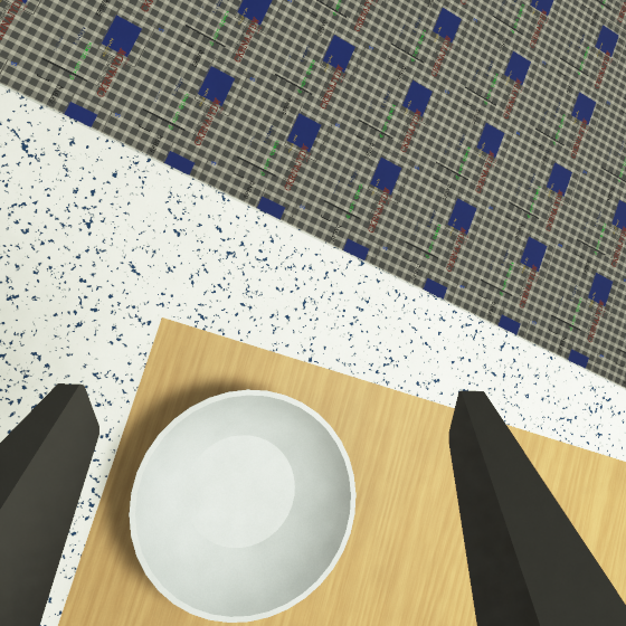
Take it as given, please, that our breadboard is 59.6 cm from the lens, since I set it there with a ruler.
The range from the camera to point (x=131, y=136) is 122.9 cm.
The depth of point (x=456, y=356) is 38.3 cm.
